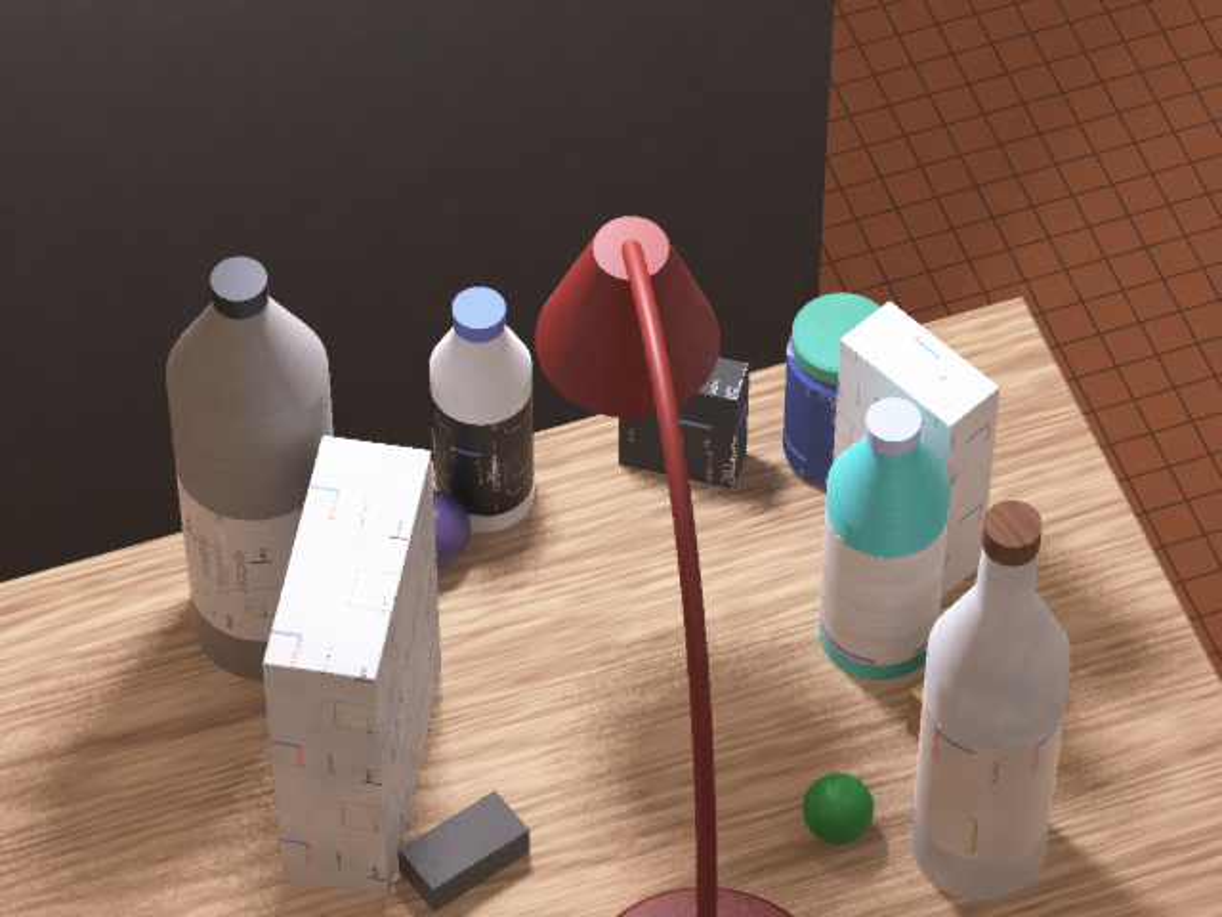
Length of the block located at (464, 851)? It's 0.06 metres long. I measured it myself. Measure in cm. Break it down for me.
Actual size = 6.0 cm (as stated)
No estimate is needed, so the answer is 6.0 cm.
